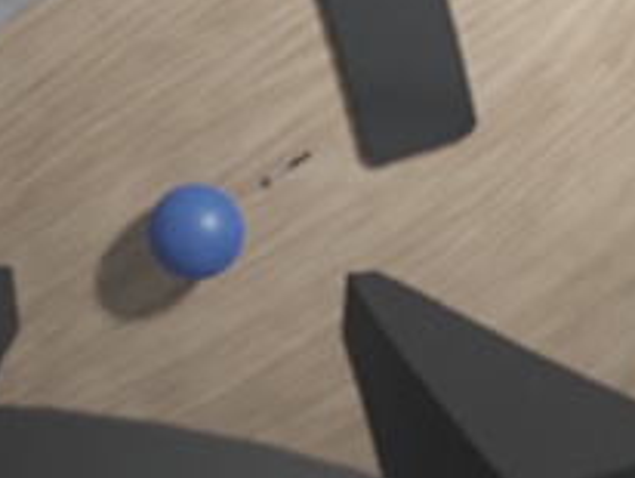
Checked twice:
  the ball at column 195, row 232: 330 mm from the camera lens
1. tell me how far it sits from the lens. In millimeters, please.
330 mm
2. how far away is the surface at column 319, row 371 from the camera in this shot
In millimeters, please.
~445 mm
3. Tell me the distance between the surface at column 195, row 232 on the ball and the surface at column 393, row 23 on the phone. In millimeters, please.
~186 mm
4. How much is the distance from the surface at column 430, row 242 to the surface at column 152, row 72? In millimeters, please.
~232 mm
